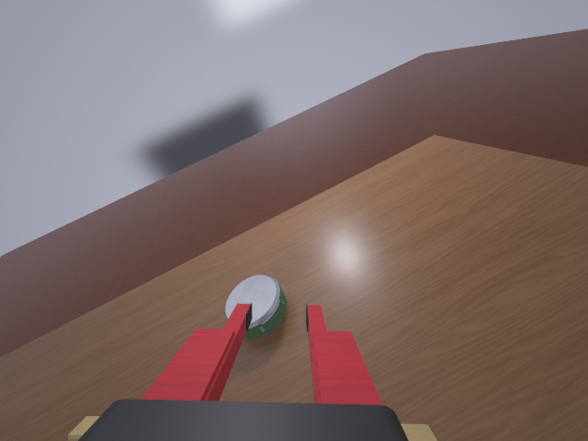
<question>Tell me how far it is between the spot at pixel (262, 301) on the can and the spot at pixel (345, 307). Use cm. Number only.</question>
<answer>11</answer>
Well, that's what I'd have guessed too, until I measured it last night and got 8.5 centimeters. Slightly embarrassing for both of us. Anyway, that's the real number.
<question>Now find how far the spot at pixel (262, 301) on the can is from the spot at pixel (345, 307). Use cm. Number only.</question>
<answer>8.5</answer>
